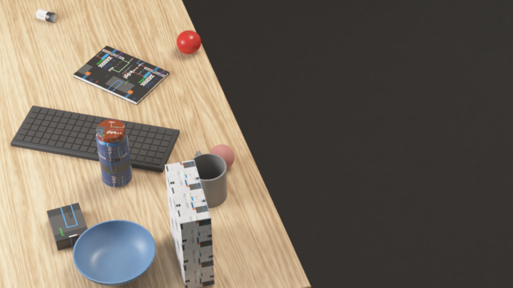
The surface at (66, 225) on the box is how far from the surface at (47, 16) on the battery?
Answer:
2.4 feet
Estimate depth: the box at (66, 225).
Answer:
7.2 feet
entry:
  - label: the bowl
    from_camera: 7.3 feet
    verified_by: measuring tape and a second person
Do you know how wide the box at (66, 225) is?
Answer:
0.2 feet
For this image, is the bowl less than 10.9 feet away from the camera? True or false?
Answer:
True
